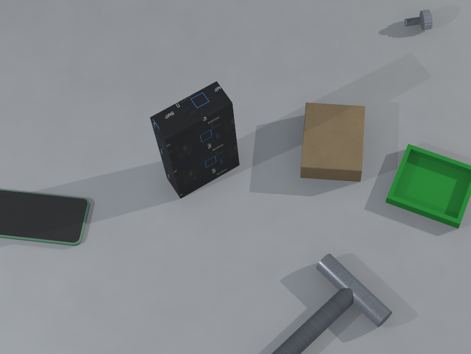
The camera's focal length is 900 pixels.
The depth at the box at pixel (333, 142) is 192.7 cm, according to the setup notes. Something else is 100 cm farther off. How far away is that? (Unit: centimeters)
292.7
